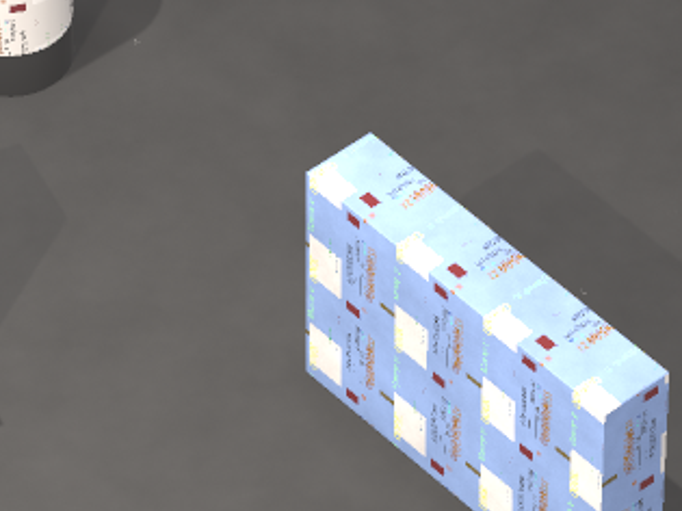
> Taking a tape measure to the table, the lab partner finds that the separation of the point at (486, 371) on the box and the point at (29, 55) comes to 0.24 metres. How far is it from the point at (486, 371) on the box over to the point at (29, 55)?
0.24 metres
